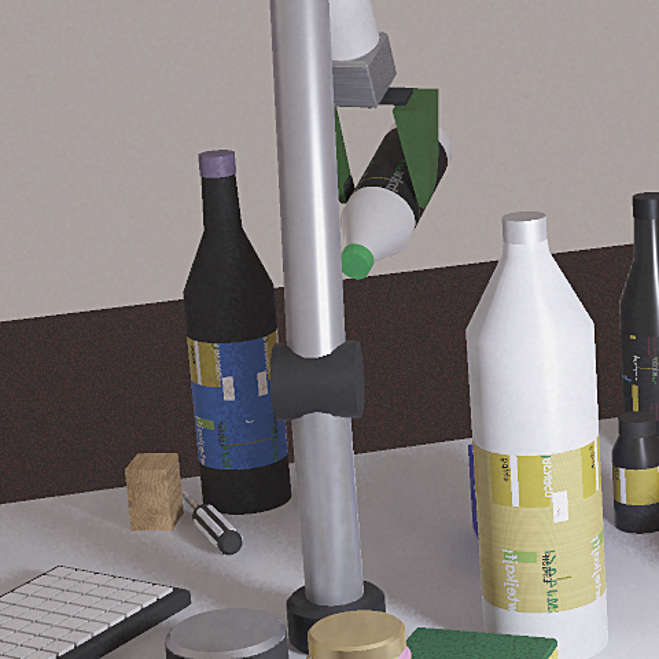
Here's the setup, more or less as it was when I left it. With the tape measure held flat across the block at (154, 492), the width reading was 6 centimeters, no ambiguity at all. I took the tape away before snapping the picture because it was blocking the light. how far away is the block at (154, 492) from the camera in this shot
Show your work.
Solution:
True span = 6.0 cm (as stated)
Endpoints: (128, 494), (180, 489)
Span in pixels = sqrt((180 - 128)**2 + (494 - 489)**2) = 52 px
Focal length ~ 2320 px
Distance = focal length * true span / span in pixels = 2320 * 6.0 / 52 = 267.7 cm
